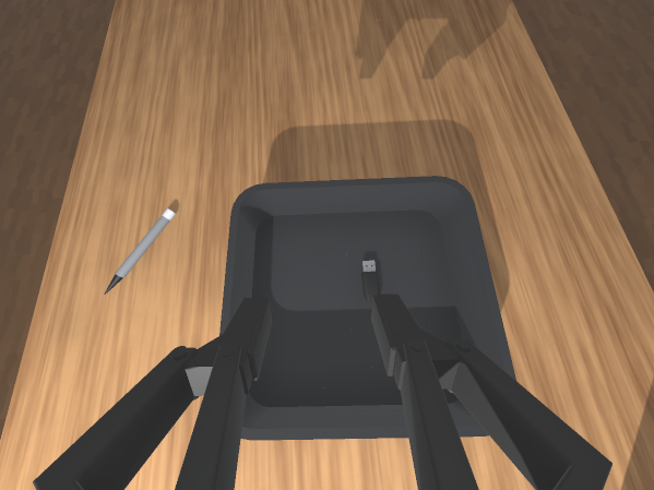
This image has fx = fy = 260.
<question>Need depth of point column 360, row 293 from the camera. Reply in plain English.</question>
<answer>Point column 360, row 293 sits 25.6 cm from the camera.</answer>
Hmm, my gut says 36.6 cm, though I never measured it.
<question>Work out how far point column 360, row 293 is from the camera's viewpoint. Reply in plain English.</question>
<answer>Along the camera's viewing axis, point column 360, row 293 is 25.6 cm out.</answer>
